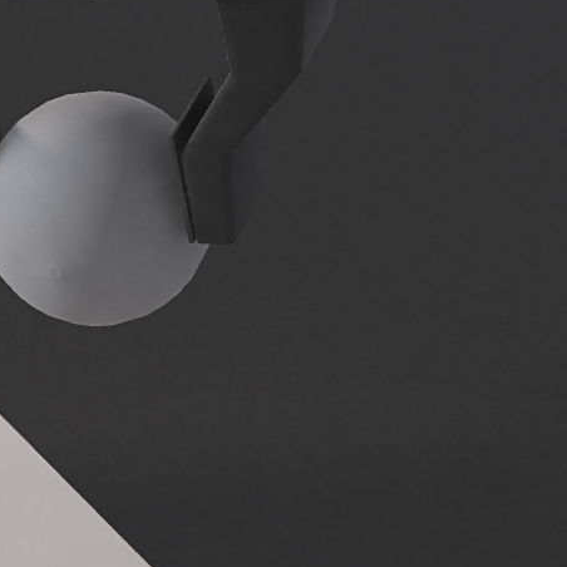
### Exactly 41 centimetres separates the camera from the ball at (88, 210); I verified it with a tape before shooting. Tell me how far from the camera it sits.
41 centimetres.

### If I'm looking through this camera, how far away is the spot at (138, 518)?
281.1 centimetres.

